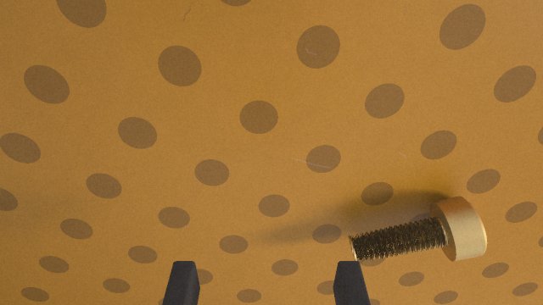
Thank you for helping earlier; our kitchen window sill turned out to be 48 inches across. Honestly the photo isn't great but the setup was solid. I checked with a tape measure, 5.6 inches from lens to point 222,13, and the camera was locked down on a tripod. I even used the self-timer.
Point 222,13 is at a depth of 5.6 inches.
